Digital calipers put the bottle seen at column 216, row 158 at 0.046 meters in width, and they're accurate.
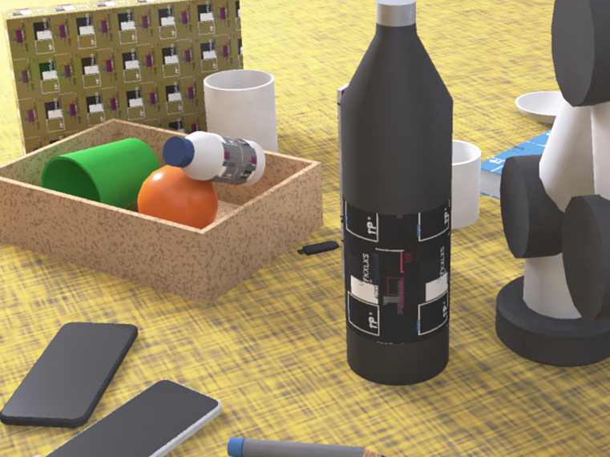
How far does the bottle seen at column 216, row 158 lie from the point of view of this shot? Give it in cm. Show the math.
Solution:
Real size = 4.6 cm (as stated)
Opposite edges: (210, 180), (217, 135)
Apparent size = sqrt((217 - 210)^2 + (180 - 135)^2) = 46 px
Focal length: about 1020 px
Depth = focal length * real size / apparent size = 1020 * 4.6 / 46 = 102.0 cm
